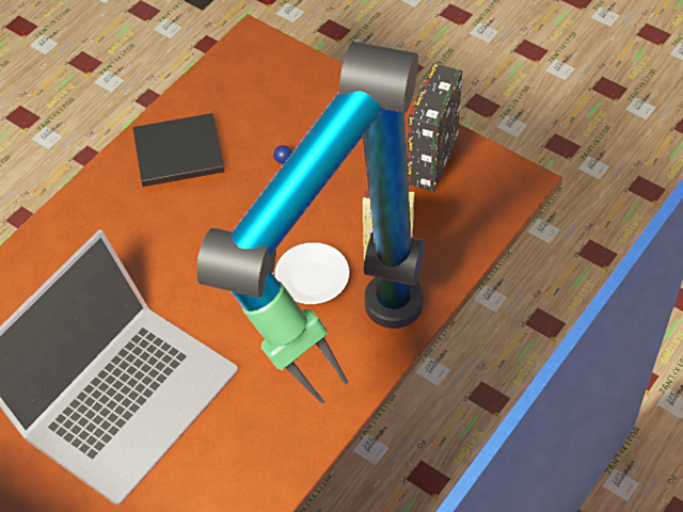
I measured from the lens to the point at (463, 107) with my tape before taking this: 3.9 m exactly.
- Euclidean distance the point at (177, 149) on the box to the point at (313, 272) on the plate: 0.4 m
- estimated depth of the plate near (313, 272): 2.6 m
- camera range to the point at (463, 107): 3.9 m
